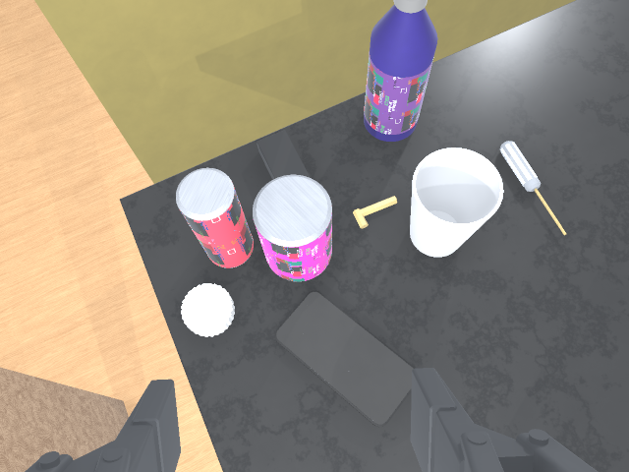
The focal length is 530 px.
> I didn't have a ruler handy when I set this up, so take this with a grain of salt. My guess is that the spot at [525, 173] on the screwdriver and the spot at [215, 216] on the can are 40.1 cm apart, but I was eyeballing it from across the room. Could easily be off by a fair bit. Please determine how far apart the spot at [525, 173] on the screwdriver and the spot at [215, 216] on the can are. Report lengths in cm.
35.2 cm
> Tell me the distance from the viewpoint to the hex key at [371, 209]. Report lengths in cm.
59.3 cm
